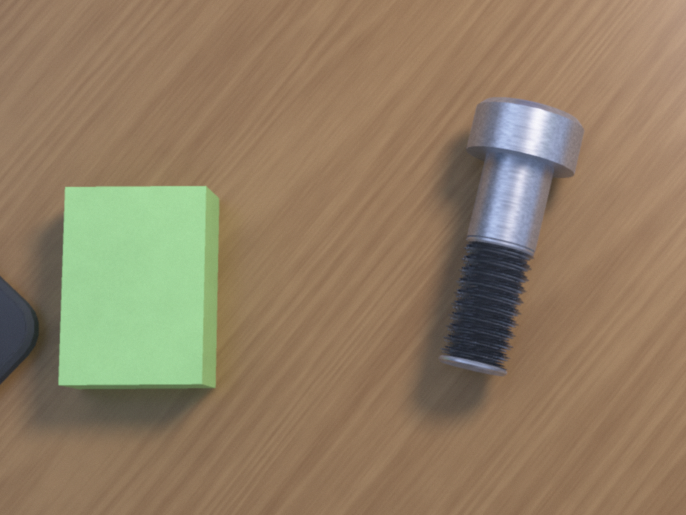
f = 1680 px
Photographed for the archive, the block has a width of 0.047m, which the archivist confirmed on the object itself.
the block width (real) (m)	0.047
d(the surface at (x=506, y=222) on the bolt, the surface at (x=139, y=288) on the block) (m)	0.115
